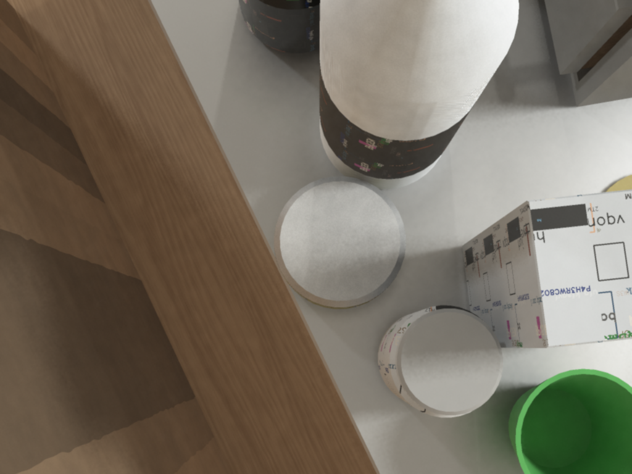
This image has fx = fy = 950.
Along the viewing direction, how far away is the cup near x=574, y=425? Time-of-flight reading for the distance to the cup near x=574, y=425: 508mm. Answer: 508mm
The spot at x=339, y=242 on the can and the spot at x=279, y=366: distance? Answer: about 670mm
